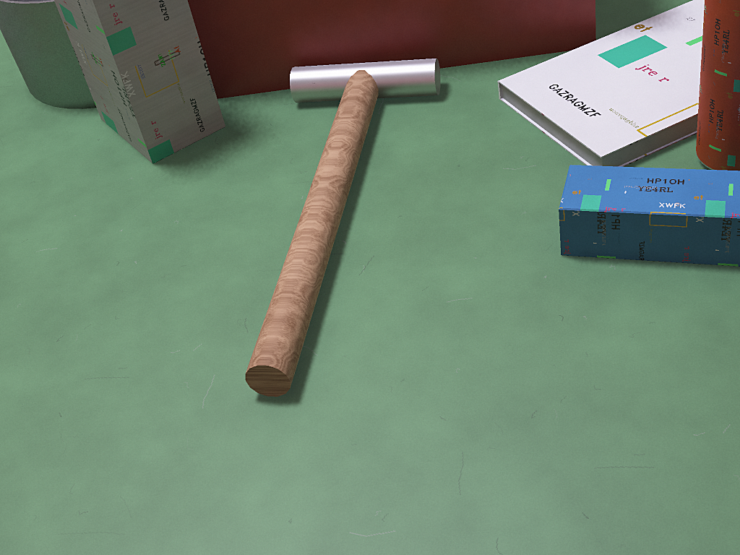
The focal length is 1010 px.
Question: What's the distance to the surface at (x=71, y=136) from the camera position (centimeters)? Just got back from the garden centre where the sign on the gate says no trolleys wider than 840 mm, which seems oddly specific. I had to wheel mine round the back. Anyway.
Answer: 79.2 cm.

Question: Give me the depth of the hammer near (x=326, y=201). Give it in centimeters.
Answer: The depth is 63 cm.

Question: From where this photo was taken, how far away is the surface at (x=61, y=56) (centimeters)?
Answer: Maybe 79 cm.

